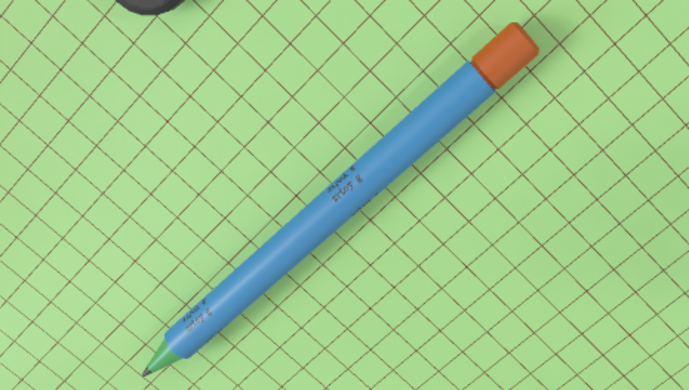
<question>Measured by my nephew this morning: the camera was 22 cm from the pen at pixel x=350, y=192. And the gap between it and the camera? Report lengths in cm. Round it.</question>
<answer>22 cm</answer>
